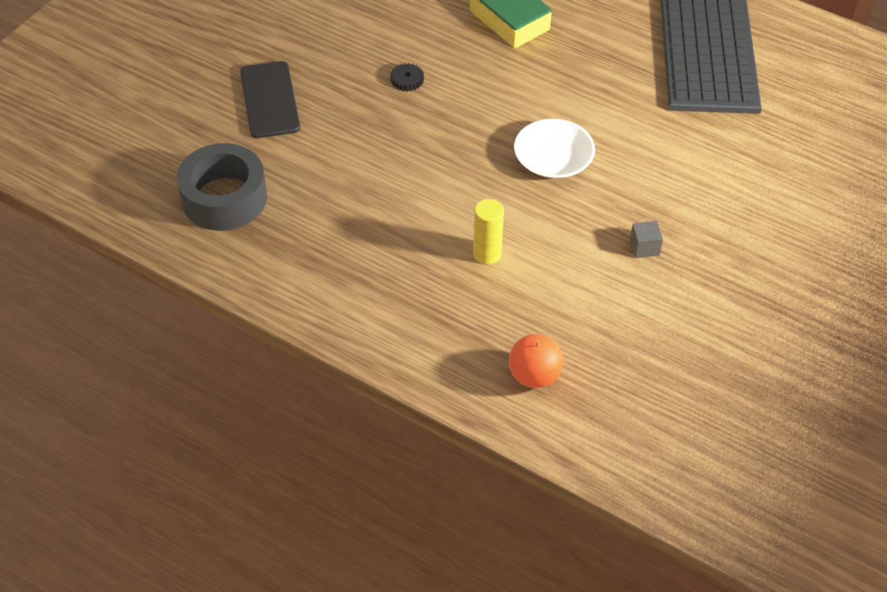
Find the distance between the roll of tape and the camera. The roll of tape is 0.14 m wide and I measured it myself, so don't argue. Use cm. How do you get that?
Real size ≈ 14.0 cm (from the question)
Edge pixels: (180, 195), (264, 178)
Size in the image = √((264 - 180)² + (195 - 178)²) = 86 px
Focal length ≈ 1370 px
Distance = focal length · real size / size in the image = 1370 · 14.0 / 86 = 223.0 cm
